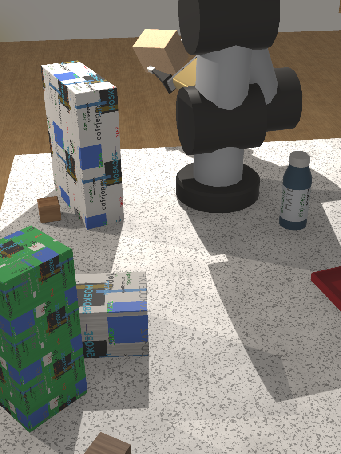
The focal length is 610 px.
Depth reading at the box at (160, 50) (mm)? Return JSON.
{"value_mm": 1202}
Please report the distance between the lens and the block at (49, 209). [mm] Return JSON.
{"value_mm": 950}
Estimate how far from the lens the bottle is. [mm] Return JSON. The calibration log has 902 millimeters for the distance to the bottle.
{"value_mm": 902}
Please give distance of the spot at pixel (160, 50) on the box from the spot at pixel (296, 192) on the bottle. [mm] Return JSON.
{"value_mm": 467}
